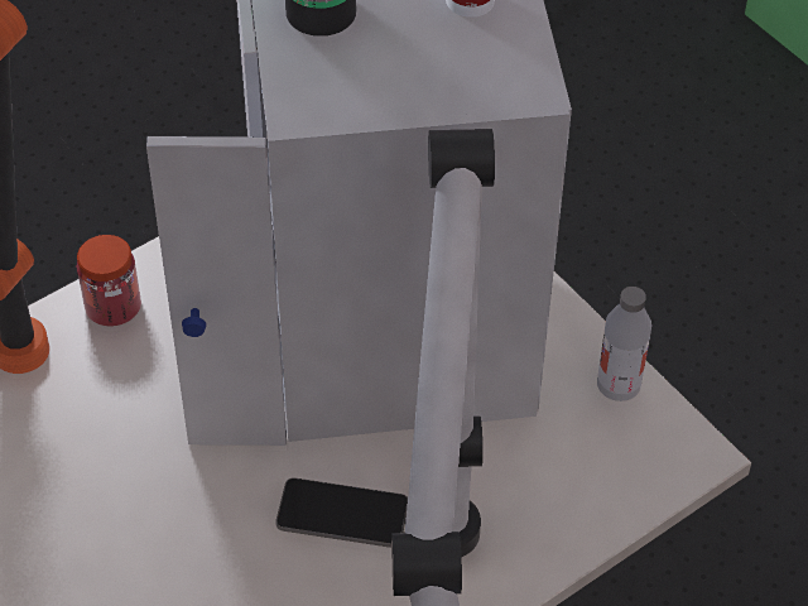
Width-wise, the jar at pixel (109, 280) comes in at 0.07 m.
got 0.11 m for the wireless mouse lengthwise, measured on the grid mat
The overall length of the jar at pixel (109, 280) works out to 0.12 m.
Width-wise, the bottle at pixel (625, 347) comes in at 0.05 m.
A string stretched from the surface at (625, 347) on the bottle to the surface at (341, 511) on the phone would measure 0.4 m.
